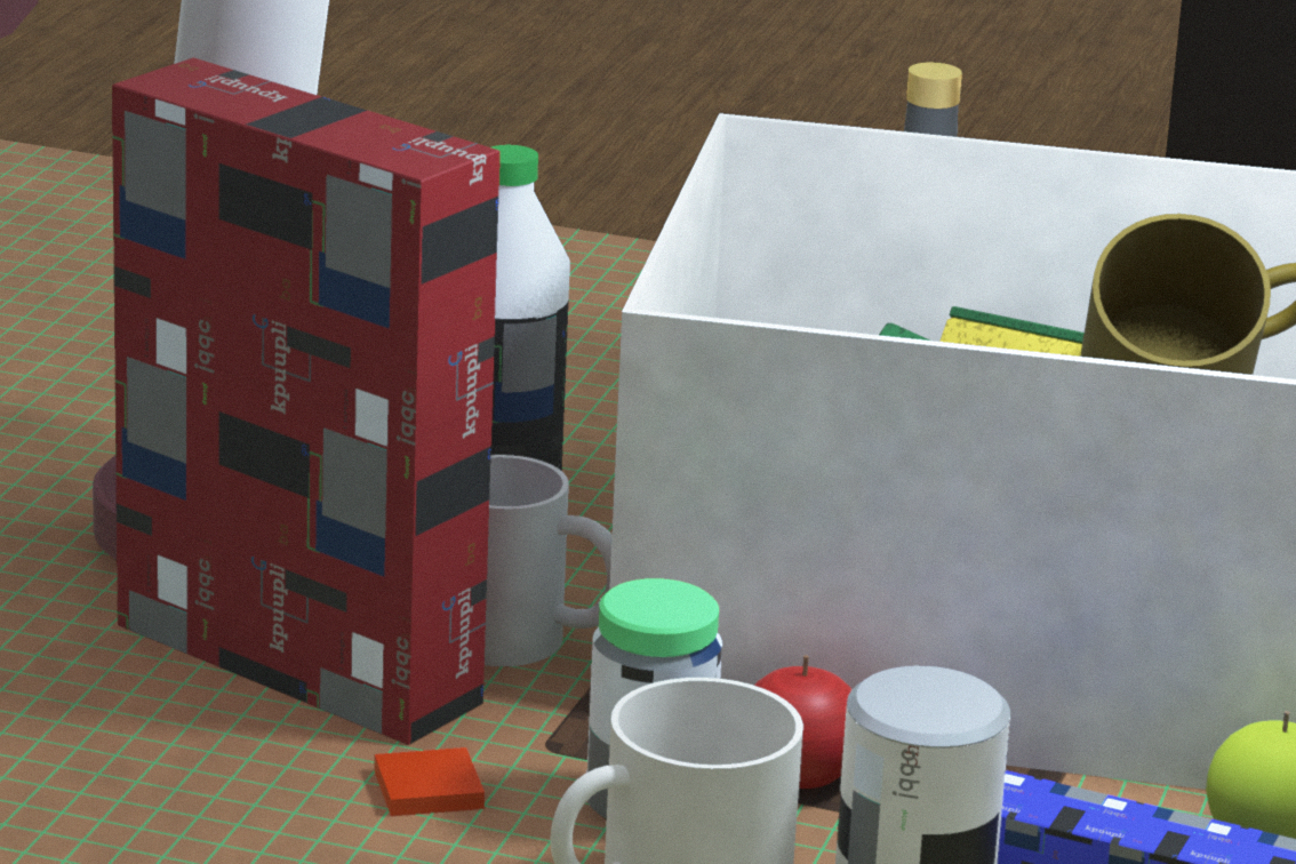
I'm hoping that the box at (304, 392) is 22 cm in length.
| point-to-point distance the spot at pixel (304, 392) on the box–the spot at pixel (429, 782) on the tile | 20 cm. |
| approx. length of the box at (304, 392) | 31 cm. |
